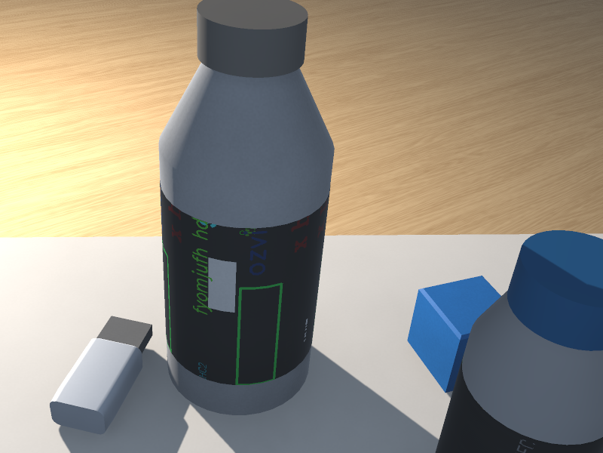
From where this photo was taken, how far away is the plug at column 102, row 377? 24 centimetres
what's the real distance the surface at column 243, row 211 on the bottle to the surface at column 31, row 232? 72.5 centimetres
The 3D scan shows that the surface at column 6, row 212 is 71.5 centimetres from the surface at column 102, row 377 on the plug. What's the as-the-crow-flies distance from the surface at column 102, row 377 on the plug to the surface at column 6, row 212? 71.5 centimetres
